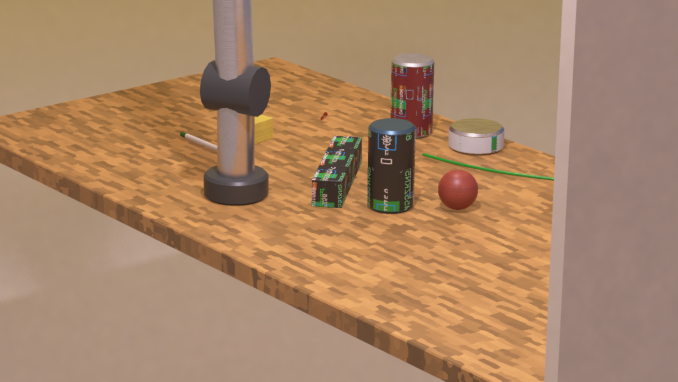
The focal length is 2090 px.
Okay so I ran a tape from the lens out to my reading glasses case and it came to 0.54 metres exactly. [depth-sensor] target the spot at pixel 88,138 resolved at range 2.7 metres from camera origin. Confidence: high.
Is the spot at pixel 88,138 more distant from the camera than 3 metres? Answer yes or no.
no
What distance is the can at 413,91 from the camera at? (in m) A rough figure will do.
2.7 metres
